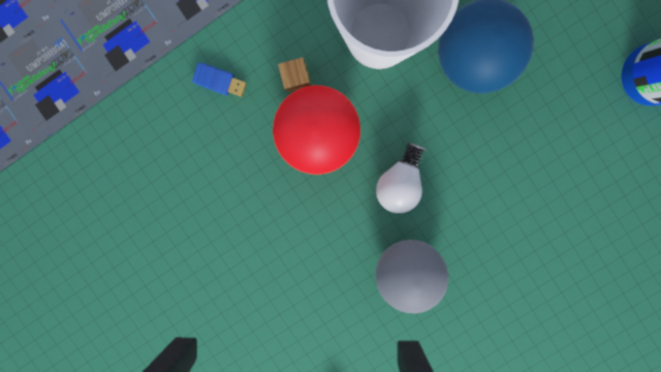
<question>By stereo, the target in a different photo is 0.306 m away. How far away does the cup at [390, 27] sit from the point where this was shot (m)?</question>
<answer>0.364 m</answer>
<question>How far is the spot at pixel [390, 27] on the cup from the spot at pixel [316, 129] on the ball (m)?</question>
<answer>0.119 m</answer>
